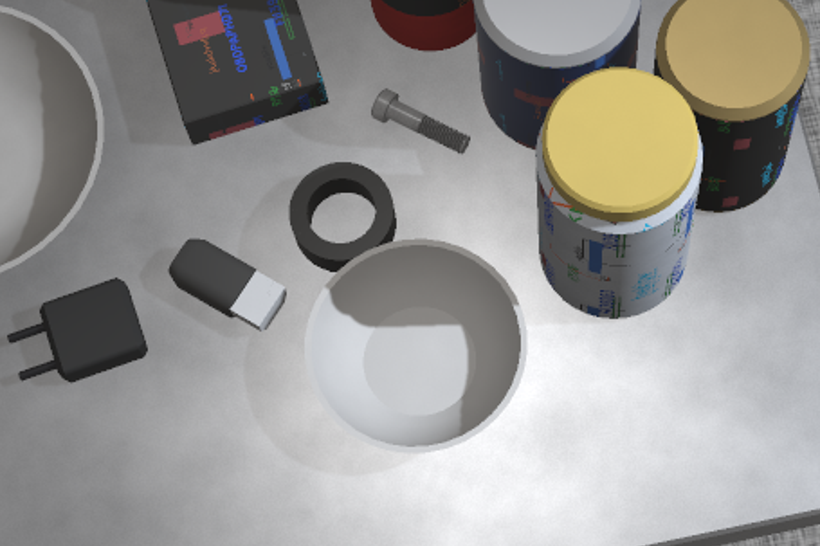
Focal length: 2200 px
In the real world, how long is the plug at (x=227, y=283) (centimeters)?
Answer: around 5.3cm
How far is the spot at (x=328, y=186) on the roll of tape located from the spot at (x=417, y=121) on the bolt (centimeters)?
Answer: around 5.2cm
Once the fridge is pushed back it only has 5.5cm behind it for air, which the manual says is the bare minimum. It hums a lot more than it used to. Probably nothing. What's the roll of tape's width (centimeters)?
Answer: around 4.7cm
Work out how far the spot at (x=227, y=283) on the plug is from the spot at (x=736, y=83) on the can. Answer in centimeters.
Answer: around 25.5cm
